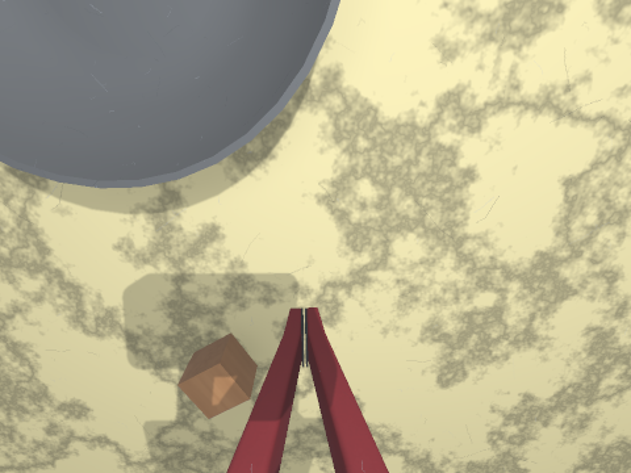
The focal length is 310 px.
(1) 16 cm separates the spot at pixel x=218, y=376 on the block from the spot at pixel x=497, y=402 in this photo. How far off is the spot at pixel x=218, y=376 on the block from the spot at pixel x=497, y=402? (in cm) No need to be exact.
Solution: 16
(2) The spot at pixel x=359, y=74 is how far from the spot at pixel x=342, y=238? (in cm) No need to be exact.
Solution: 7
